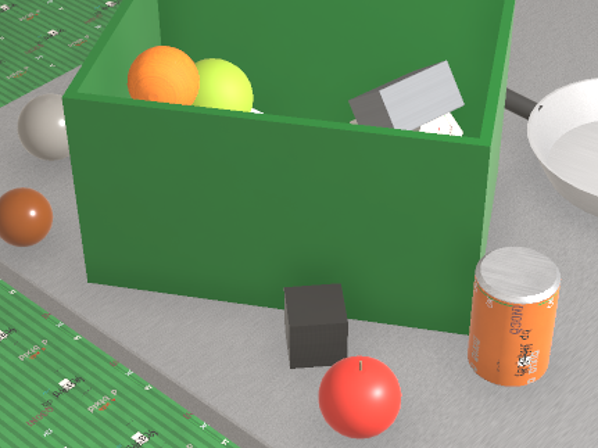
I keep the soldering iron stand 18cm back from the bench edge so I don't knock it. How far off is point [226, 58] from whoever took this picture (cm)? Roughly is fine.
143

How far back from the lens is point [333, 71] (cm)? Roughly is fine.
141

